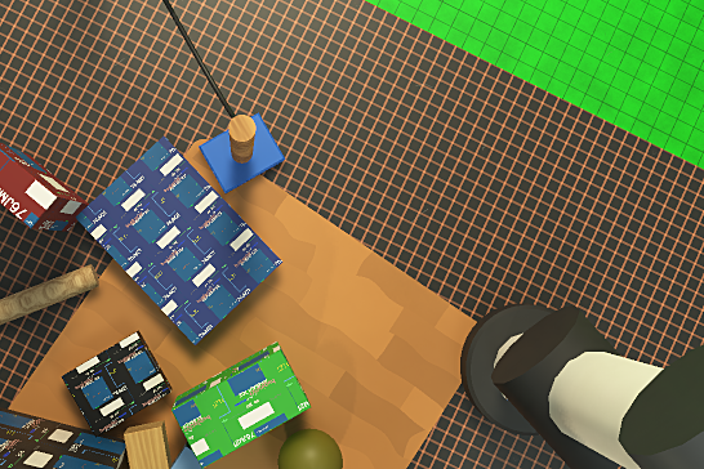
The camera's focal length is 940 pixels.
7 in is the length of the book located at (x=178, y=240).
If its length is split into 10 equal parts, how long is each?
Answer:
It works out to 0.7 in.
